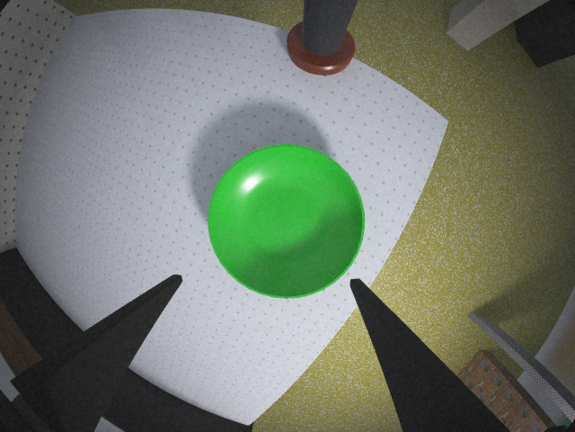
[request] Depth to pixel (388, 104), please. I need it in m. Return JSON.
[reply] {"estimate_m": 0.245}
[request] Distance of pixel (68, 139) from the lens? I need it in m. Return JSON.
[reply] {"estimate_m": 0.261}
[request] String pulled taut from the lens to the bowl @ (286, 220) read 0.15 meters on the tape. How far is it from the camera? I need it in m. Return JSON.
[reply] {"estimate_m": 0.15}
